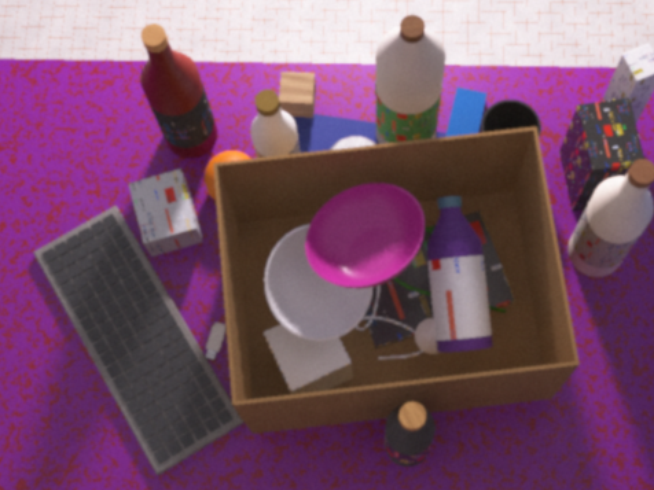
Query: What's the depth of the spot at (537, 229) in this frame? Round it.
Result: 145 cm
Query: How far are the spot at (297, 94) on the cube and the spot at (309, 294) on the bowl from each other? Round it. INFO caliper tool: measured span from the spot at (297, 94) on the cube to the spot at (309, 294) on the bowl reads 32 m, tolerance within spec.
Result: 32 m can't be right. It looks like about 32 cm.
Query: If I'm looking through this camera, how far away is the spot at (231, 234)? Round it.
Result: 150 cm
